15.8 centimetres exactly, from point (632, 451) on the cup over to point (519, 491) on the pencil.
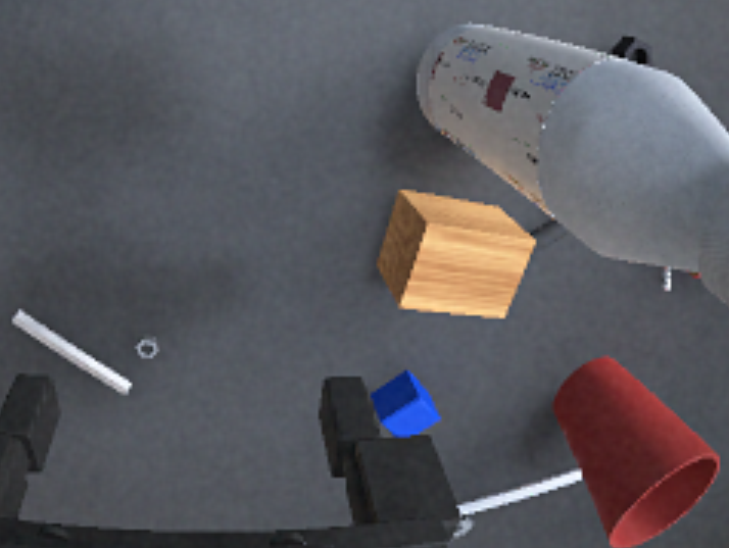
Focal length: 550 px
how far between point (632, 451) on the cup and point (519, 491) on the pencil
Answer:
According to the information above, 15.8 centimetres.
